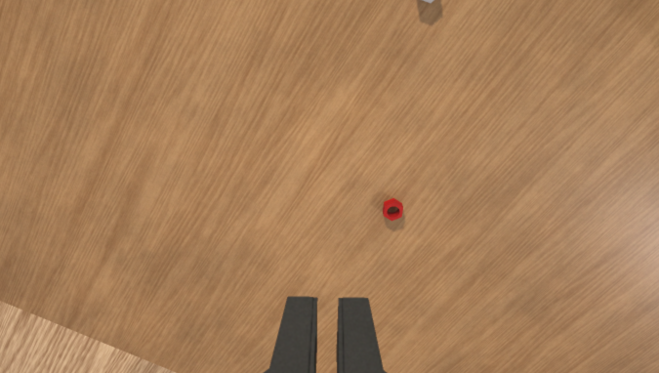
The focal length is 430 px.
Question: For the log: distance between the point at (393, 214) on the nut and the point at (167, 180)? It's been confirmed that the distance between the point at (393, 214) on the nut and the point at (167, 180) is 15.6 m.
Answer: I think there's been a mix-up: it looks like 15.6cm, not 15.6 m.

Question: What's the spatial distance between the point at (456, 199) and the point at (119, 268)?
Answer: Approximately 25.3cm.

